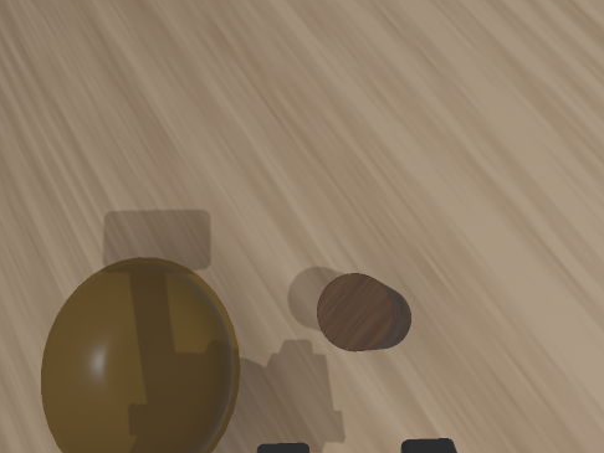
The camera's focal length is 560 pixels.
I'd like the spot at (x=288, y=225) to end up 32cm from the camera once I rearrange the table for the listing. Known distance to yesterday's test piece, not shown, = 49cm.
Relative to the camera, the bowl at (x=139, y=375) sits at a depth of 30.4cm.
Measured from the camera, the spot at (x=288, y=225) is 29.9cm away.
